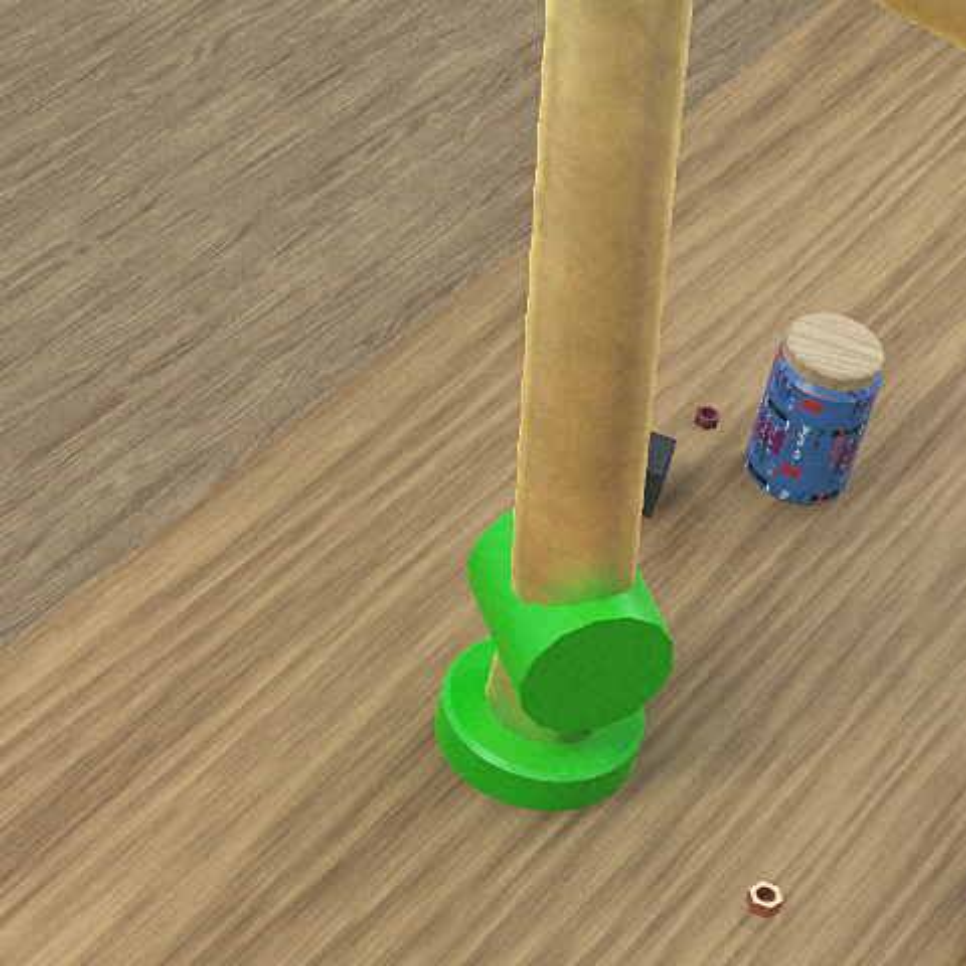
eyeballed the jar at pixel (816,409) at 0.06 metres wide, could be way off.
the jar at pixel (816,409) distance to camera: 2.33 metres.
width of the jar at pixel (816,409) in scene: 0.07 metres.
